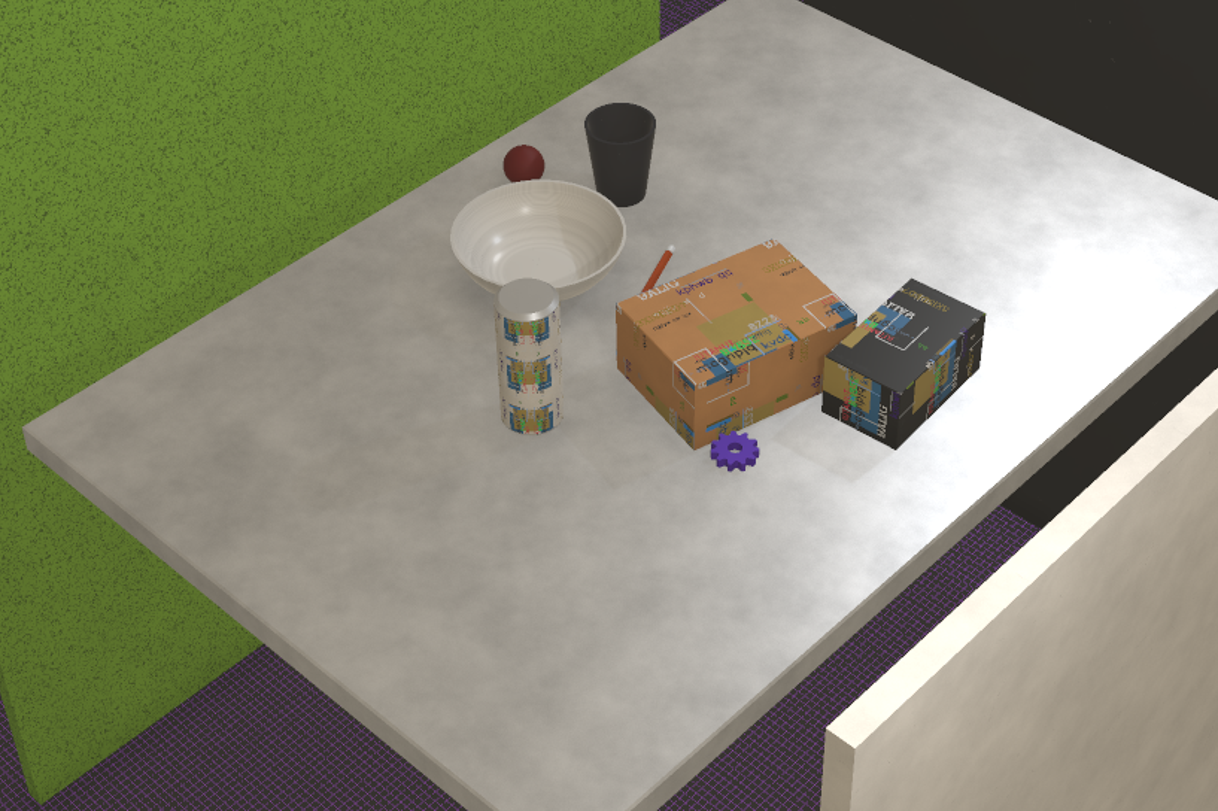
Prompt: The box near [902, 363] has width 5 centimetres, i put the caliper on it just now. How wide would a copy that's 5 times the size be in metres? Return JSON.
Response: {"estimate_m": 0.25}

